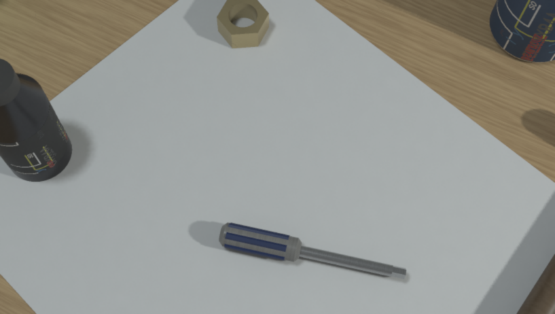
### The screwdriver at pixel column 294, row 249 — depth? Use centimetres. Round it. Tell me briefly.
Its depth is about 51 cm.

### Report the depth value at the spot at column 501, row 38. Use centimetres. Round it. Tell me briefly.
Close to 60 cm.

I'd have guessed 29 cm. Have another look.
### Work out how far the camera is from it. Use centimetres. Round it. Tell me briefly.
It's 60 cm away.

